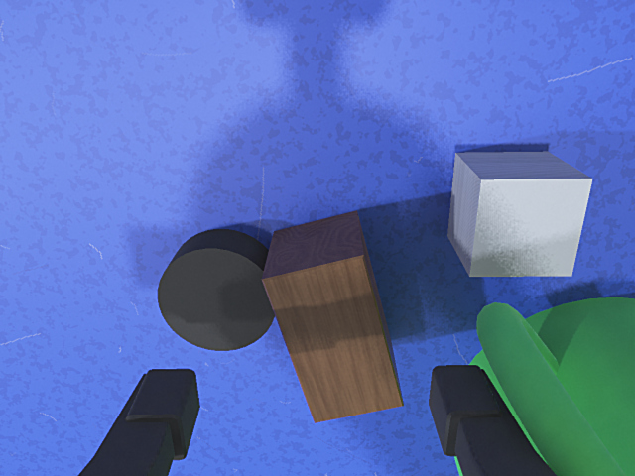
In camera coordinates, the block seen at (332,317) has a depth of 0.12 m.
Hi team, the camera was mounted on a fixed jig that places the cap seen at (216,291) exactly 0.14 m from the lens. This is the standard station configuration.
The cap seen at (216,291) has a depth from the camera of 0.14 m.
